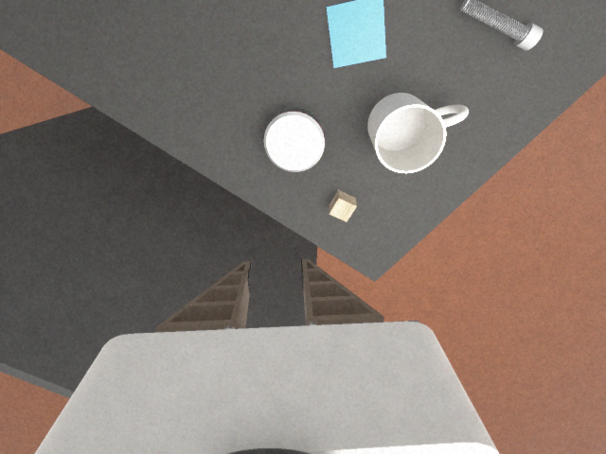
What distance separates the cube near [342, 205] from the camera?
Close to 490 millimetres.
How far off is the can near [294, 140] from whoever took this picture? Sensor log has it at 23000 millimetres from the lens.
23000 millimetres can't be right. It looks like about 439 millimetres.
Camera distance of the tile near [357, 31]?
396 millimetres.
